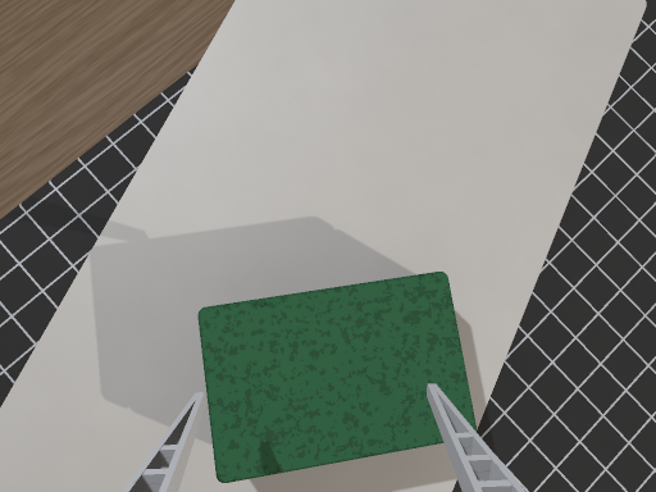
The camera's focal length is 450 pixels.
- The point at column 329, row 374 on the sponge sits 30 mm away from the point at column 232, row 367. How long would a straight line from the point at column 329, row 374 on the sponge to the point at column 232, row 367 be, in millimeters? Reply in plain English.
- 30 mm
